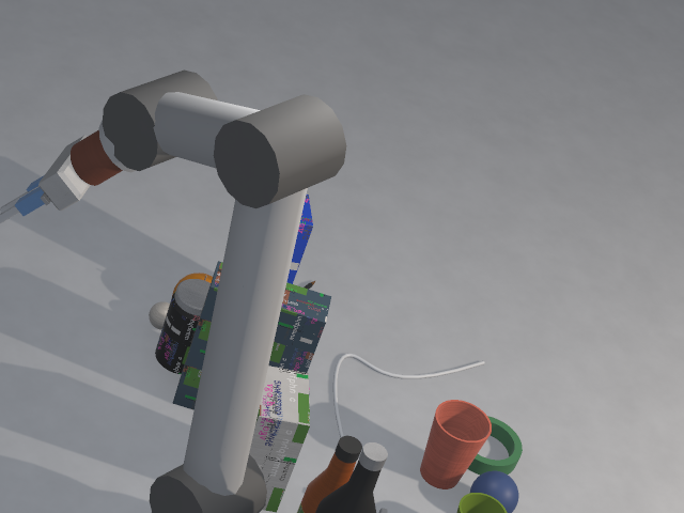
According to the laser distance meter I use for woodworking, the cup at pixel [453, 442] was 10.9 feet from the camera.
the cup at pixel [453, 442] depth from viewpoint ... 10.9 feet.
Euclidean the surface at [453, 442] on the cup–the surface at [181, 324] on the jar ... 1.6 feet.
